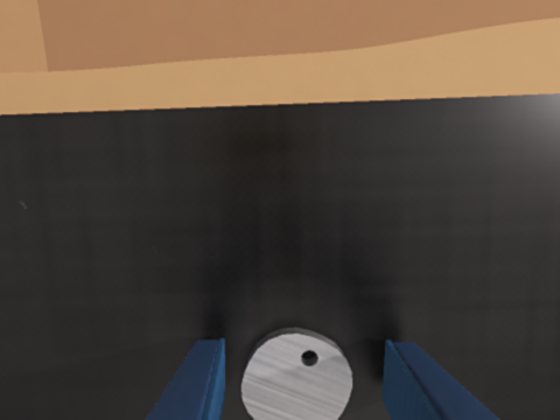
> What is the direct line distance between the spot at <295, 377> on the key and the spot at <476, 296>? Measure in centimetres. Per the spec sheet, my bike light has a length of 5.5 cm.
Approximately 4.6 cm.
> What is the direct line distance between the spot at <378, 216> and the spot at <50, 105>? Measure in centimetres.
Approximately 7.7 cm.
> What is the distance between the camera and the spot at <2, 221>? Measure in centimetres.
Approximately 9.4 cm.
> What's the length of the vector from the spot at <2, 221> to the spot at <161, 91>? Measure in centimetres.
Approximately 4.7 cm.
